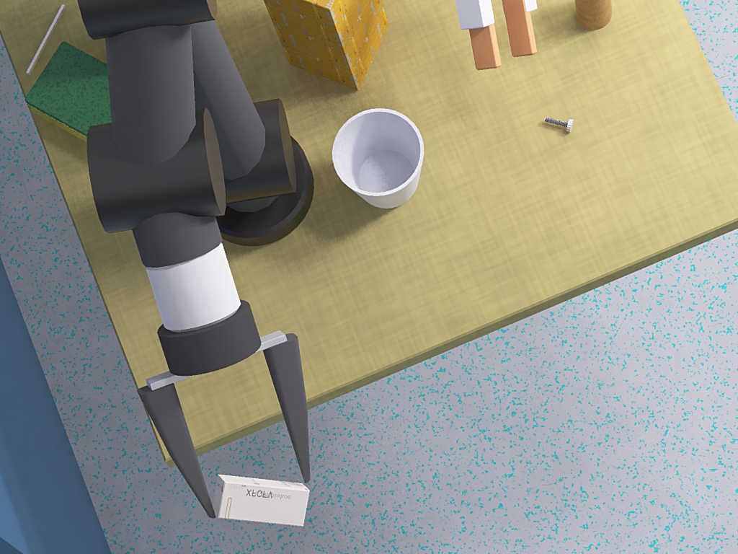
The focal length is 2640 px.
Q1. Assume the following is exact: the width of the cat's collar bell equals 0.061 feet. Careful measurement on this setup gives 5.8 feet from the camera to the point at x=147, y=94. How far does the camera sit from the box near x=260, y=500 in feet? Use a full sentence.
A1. The box near x=260, y=500 has a depth from the camera of 6.2 feet.

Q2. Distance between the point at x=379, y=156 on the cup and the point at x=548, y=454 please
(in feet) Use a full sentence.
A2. A straight line from the point at x=379, y=156 on the cup to the point at x=548, y=454 would be 2 feet long.

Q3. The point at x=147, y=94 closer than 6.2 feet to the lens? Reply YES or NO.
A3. YES

